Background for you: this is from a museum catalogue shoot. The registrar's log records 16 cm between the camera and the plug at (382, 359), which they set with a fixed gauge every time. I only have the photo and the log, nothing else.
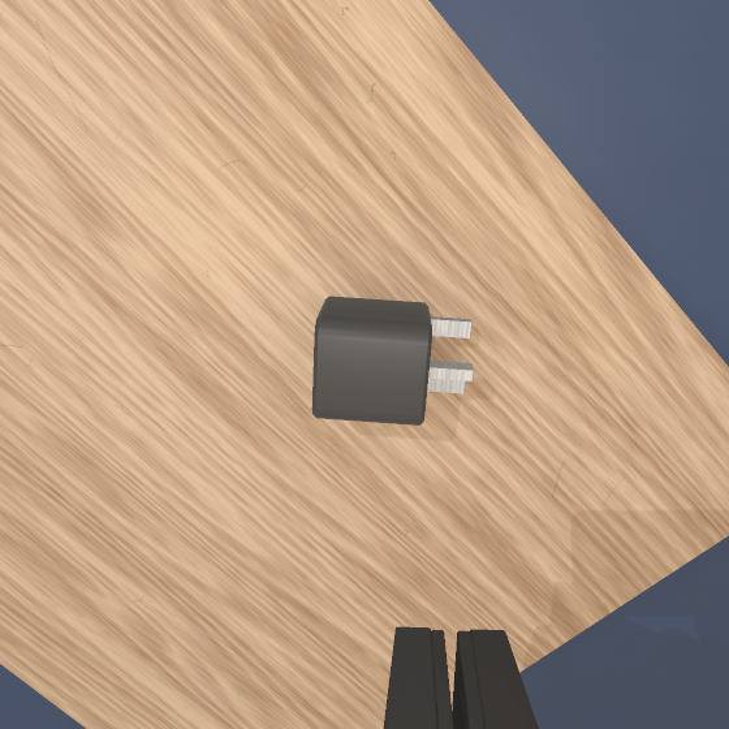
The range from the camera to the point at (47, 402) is 20.1 cm.
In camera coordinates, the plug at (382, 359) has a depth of 16 cm.
